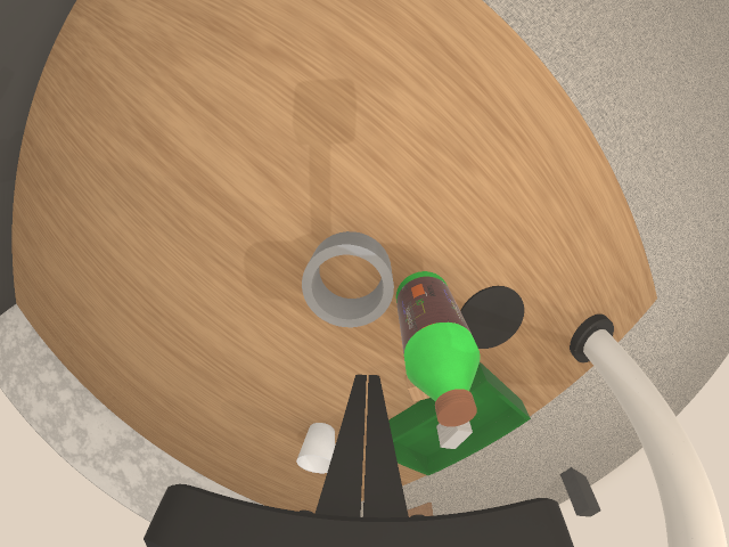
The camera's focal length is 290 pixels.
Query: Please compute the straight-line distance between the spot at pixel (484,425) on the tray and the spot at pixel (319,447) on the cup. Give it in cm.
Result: 30.3 centimetres.
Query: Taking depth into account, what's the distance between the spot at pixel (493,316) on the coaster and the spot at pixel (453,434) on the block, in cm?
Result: 20.8 centimetres.
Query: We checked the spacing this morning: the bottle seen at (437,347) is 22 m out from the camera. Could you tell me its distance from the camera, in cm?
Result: 22 m can't be right. It looks like about 22 centimetres.
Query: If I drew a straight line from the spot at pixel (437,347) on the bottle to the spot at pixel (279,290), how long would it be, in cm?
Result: 22.1 centimetres.
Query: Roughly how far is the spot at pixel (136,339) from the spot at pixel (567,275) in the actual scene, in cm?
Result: 72.9 centimetres.
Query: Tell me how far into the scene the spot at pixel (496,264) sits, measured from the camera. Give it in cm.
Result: 33.7 centimetres.
